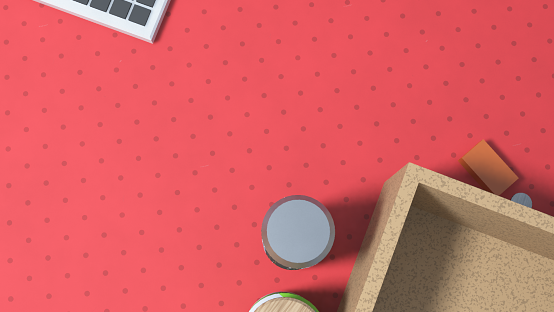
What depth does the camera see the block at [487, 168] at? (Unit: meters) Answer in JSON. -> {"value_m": 0.659}
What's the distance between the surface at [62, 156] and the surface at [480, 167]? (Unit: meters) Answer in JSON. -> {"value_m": 0.374}
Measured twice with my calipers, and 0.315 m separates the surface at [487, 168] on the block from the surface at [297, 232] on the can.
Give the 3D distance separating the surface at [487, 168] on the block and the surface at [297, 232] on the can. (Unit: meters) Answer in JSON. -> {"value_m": 0.315}
